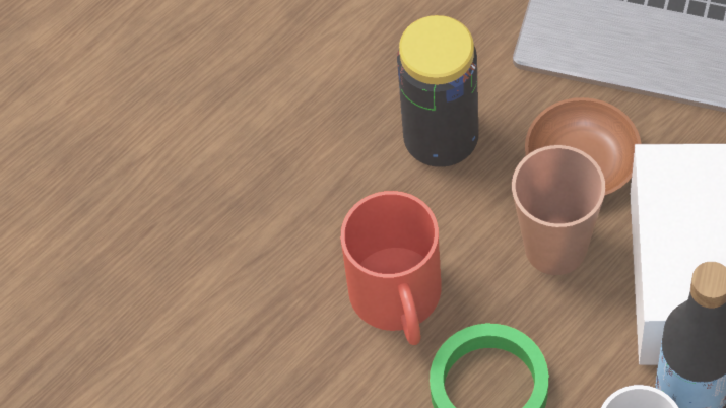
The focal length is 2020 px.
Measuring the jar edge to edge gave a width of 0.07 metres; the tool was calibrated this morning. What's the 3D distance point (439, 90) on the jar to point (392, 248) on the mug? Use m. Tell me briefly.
Straight line: 0.17 metres.

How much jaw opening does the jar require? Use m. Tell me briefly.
0.07 metres

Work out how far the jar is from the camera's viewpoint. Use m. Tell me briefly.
It's 1.81 metres away.

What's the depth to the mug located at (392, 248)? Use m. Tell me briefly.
It's 1.87 metres away.

